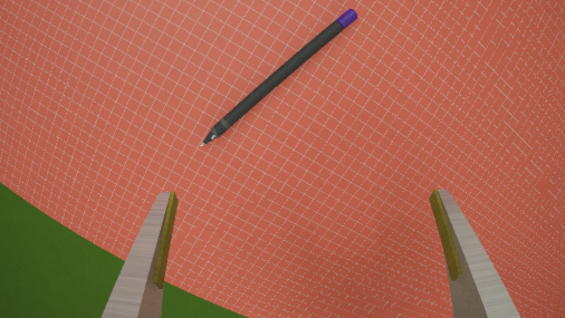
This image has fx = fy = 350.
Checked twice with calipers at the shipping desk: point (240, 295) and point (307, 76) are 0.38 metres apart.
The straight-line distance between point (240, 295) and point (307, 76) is 0.38 metres.
